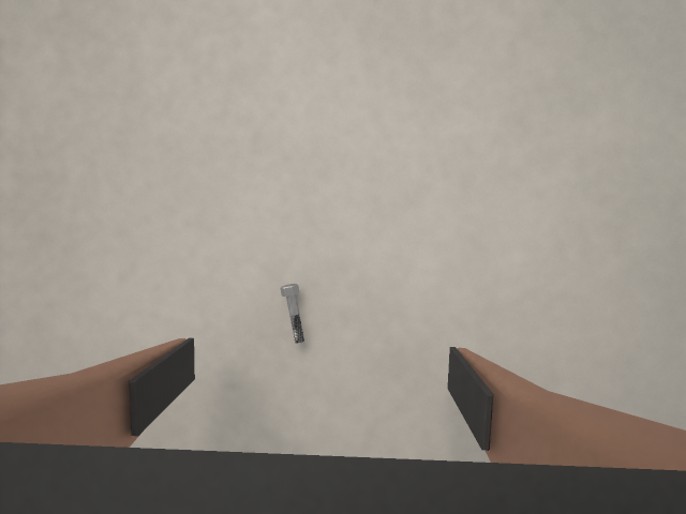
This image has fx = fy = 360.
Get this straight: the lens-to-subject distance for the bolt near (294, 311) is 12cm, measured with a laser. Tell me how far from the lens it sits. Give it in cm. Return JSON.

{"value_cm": 12}

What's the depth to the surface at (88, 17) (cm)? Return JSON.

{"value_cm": 11.6}

